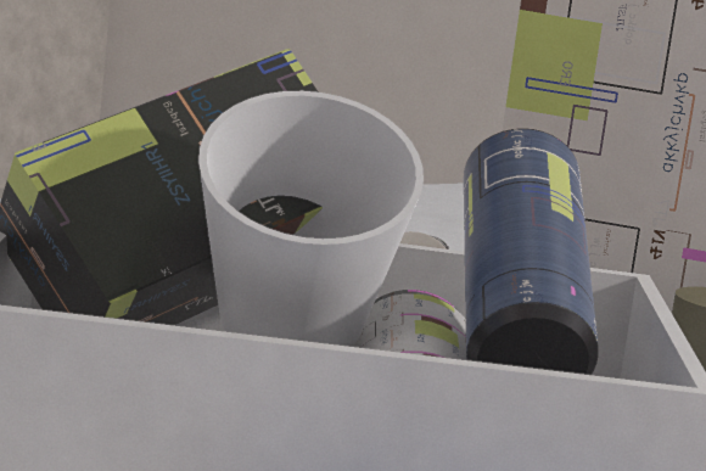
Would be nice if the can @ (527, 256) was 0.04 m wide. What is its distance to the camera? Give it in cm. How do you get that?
Actual span ≈ 5.1 cm
Endpoints: (465, 252), (587, 250)
Apparent span = sqrt((587 - 465)^2 + (252 - 250)^2) = 122 px
Focal length ≈ 1800 px
Depth = focal length * actual span / apparent span = 1800 * 5.1 / 122 = 75.2 cm
